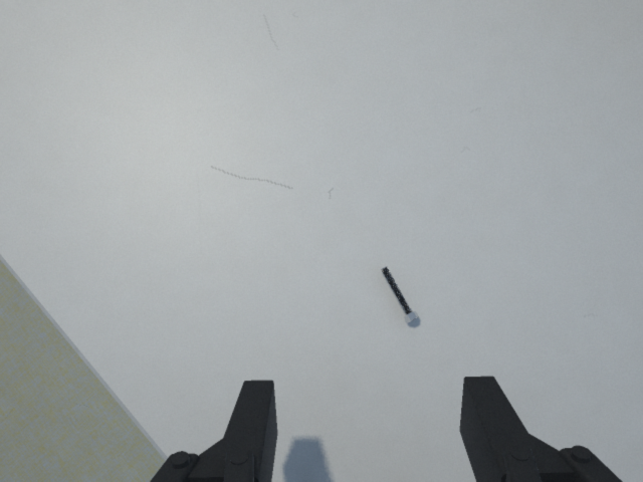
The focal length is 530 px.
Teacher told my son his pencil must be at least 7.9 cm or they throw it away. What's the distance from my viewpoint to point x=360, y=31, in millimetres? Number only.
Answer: 242
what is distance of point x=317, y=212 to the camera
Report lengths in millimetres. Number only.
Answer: 220
